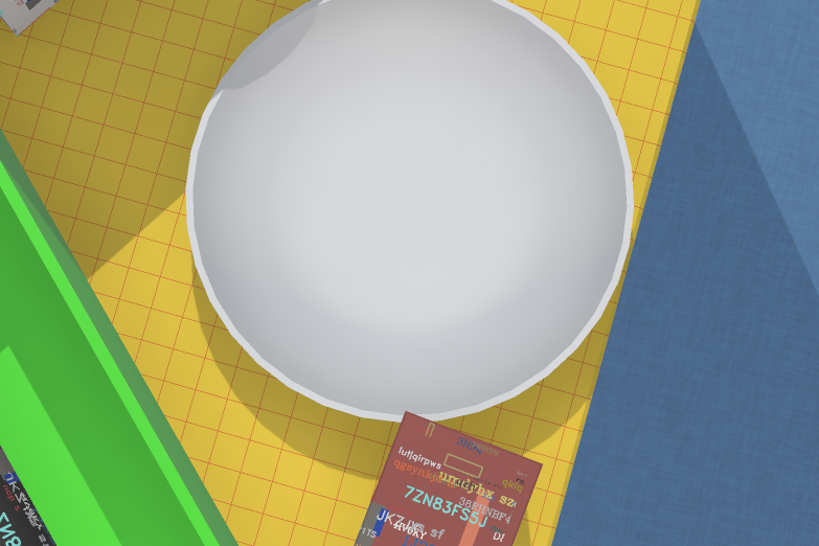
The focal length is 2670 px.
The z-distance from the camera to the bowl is 116.5 centimetres.
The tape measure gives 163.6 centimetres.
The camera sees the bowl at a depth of 163.6 centimetres.
